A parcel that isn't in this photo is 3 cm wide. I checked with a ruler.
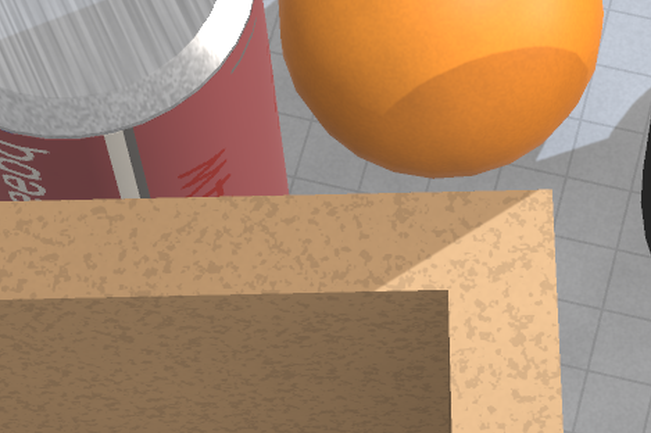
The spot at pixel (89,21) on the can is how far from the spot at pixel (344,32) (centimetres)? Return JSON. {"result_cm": 10.2}
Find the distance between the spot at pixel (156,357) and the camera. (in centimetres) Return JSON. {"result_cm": 32}
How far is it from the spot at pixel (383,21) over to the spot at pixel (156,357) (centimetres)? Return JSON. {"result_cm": 14.5}
